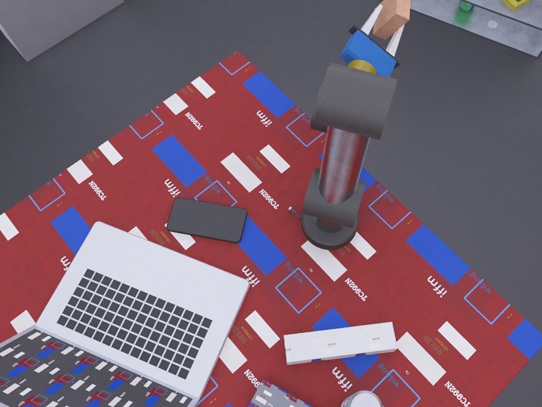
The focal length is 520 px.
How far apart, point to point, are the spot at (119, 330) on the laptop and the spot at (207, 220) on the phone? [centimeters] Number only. 26.2
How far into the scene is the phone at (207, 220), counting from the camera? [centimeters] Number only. 103.9
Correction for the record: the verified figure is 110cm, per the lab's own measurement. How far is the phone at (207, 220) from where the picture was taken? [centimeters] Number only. 110
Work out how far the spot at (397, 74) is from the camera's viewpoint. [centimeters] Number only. 225.1
